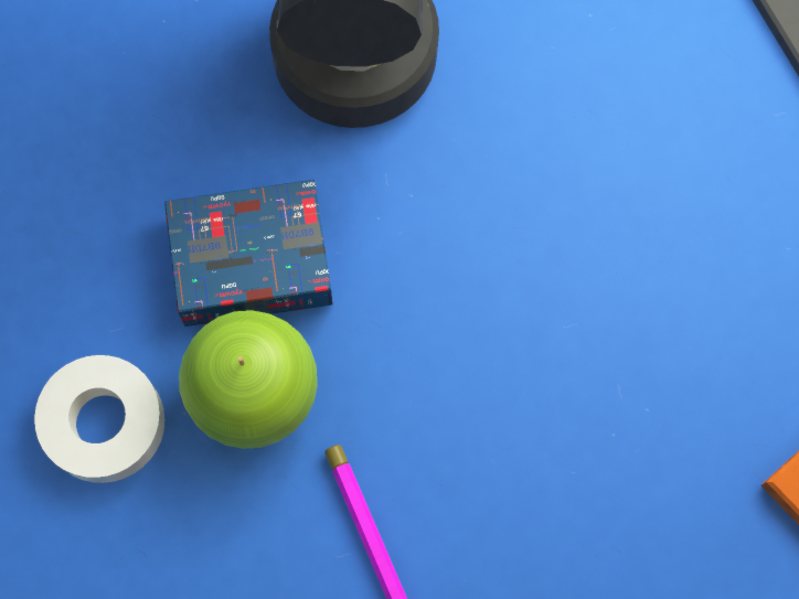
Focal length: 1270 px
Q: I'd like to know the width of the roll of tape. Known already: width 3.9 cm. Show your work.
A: Physical span = 3.9 cm (as stated)
No estimate is needed, so the answer is 3.9 cm.
